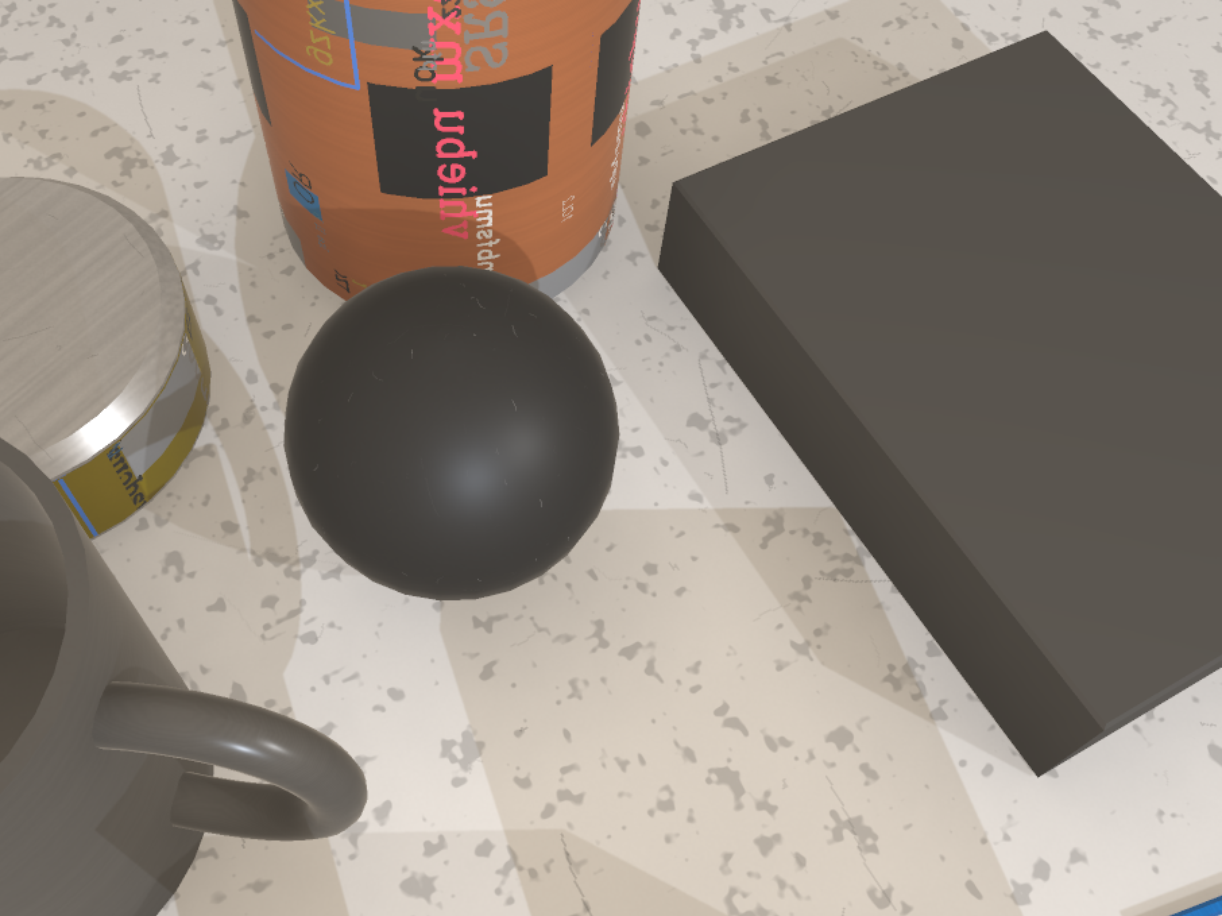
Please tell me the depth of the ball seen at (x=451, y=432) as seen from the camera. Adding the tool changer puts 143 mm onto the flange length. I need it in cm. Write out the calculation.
Physical size: about 6.3 cm
Endpoints: (286, 405), (614, 460)
Size in pixels = sqrt((614 - 286)^2 + (460 - 405)^2) = 333 px
Focal length: about 1210 px
Depth = focal length * physical size / size in pixels = 1210 * 6.3 / 333 = 22.9 cm
